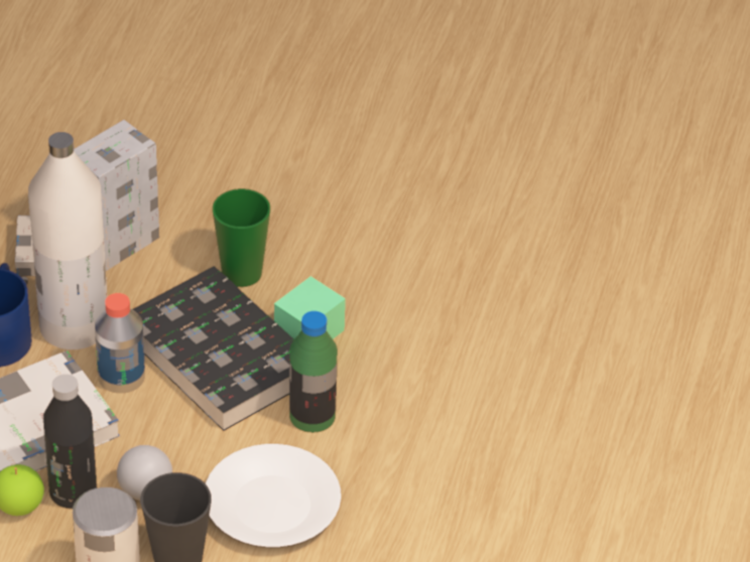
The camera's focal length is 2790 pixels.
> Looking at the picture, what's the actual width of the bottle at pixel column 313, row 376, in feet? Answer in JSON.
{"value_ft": 0.2}
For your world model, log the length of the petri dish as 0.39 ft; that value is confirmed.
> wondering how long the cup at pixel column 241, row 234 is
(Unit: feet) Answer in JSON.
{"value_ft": 0.4}
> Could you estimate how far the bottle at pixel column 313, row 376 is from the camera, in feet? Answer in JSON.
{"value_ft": 10.9}
